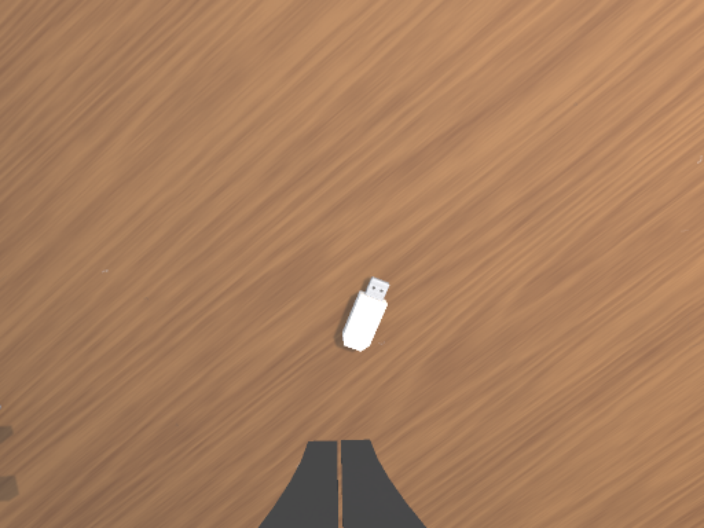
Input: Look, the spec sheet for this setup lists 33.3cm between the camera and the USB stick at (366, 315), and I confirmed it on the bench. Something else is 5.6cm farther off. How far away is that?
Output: 38.9cm
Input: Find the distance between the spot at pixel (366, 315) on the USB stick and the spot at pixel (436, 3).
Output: 18.9cm
